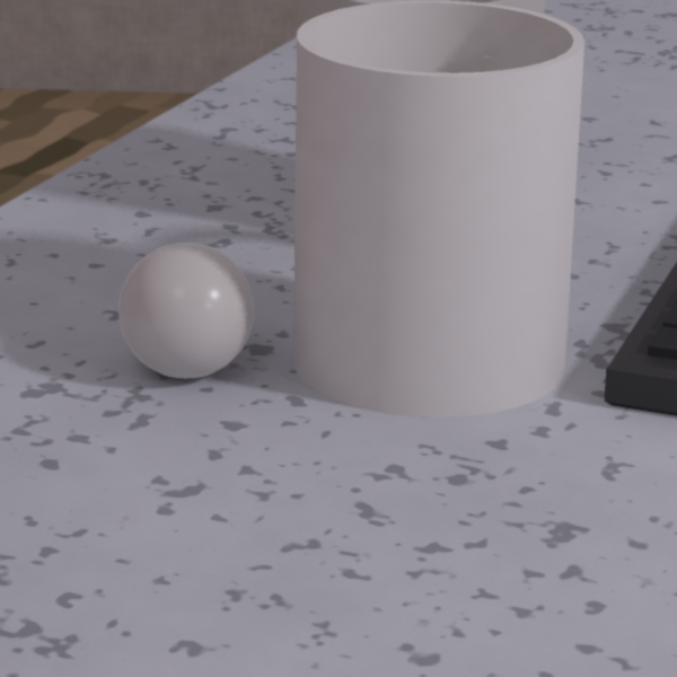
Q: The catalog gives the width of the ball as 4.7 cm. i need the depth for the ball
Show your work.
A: Real size ≈ 4.7 cm (given)
Opposite edges: (119, 310), (253, 310)
Size in pixels = 253 - 119 = 134 px
Focal length ≈ 2310 px
Depth = focal length * real size / size in pixels = 2310 * 4.7 / 134 = 81.0 cm
